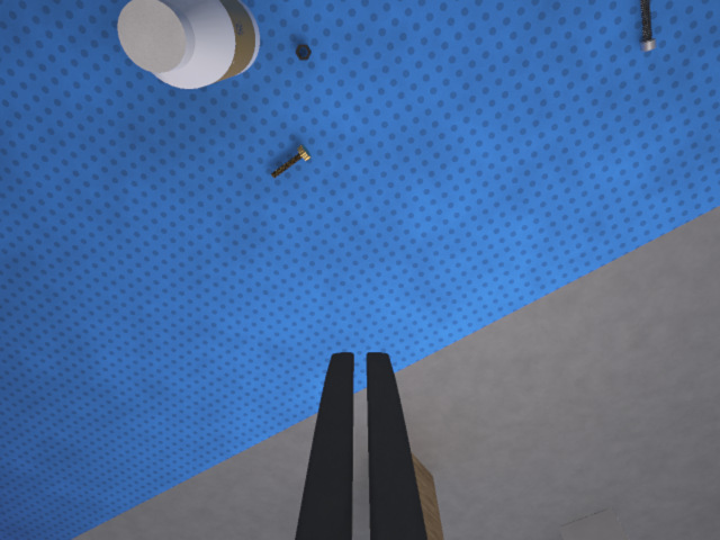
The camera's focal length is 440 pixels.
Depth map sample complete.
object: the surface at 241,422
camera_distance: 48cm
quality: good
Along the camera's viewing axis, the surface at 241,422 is 48cm out.
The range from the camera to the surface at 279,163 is 34.7cm.
